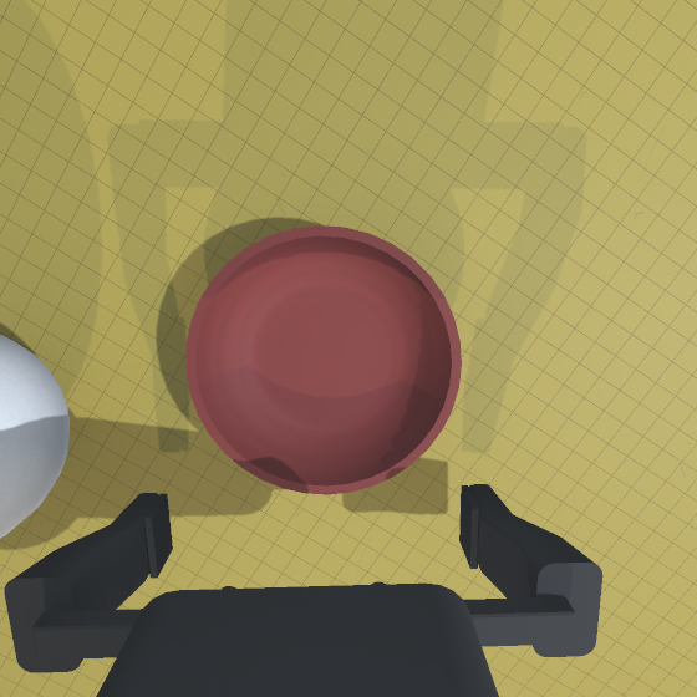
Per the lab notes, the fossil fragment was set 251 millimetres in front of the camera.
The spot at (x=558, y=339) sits 173 millimetres from the camera.
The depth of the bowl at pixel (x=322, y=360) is 170 millimetres.
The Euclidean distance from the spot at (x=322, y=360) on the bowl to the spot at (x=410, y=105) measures 85 millimetres.
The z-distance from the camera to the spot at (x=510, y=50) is 155 millimetres.
